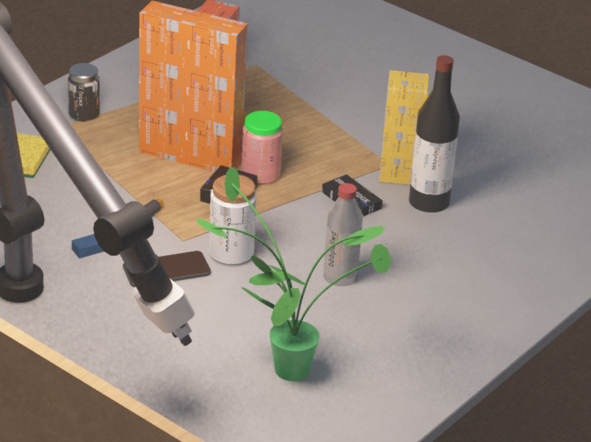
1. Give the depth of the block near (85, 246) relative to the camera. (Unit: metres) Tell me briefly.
About 3.2 m.
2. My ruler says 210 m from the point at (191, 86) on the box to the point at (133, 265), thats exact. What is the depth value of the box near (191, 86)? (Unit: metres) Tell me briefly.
Looks like 3.4 m.
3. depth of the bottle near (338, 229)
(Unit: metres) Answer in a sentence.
The depth is 3.1 m.
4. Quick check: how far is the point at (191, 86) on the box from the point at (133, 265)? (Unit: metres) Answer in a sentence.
That 210 m doesn't fit this picture. I'd estimate 0.7 m.
